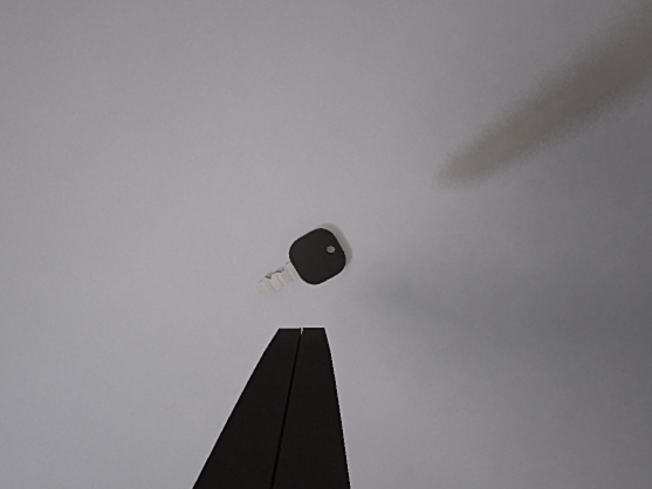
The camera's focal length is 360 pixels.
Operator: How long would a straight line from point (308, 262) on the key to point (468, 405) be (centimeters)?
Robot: It comes to 11.4 cm.
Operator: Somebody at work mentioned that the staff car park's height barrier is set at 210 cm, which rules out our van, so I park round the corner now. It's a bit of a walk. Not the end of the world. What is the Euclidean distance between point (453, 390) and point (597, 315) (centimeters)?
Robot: I'd say 7.9 cm.
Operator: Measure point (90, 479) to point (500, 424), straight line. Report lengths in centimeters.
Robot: approx 22.7 cm
